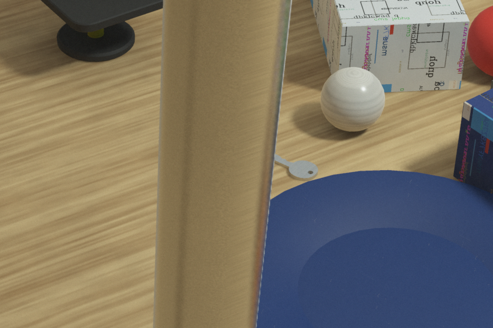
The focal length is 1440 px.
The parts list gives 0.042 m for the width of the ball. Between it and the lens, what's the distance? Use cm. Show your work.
Real size = 4.2 cm (your figure)
Edge pixels: (320, 99), (384, 99)
Size in the image = 384 - 320 = 64 px
Distance = focal length * real size / size in the image = 1440 * 4.2 / 64 = 94.5 cm
